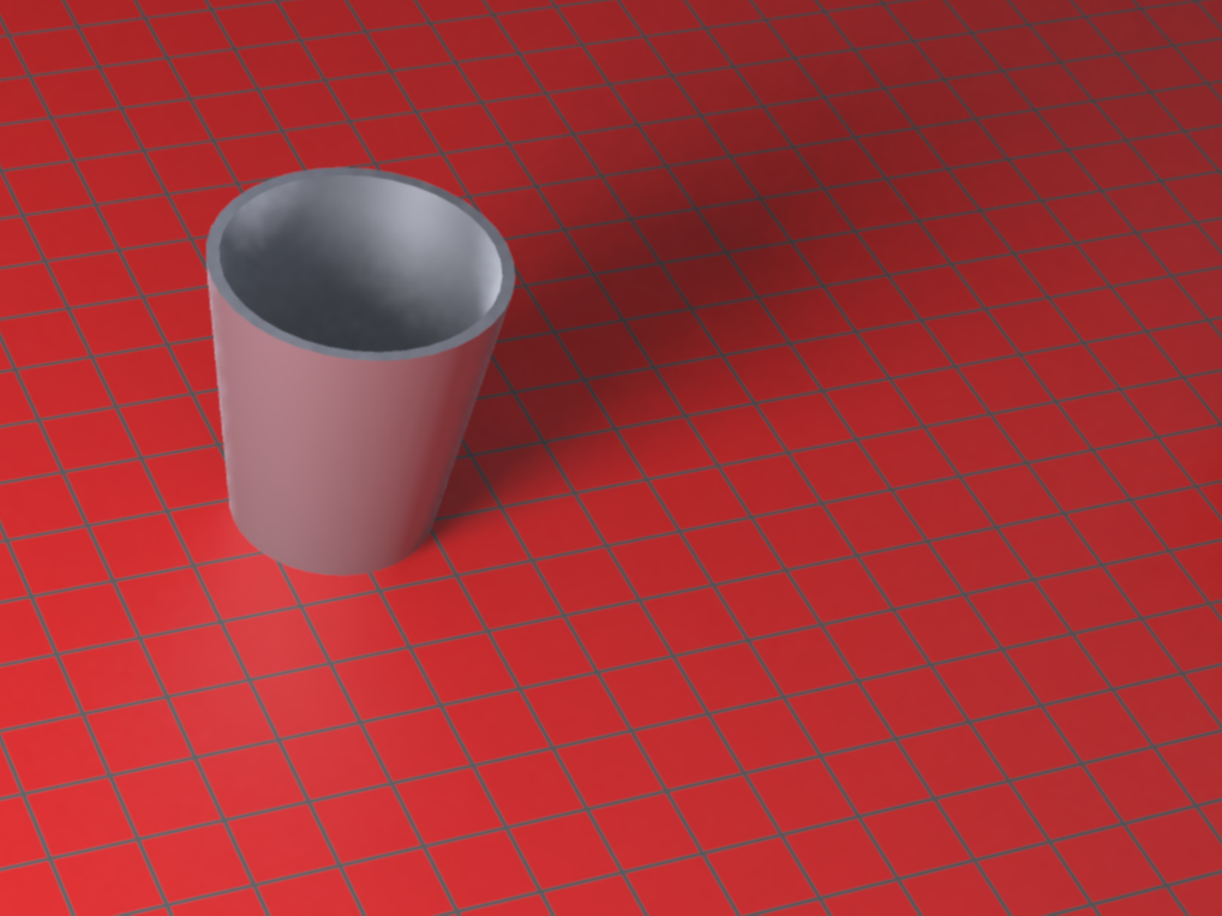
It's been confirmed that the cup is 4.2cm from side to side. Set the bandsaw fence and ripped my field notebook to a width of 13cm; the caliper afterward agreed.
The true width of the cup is 4.2cm.
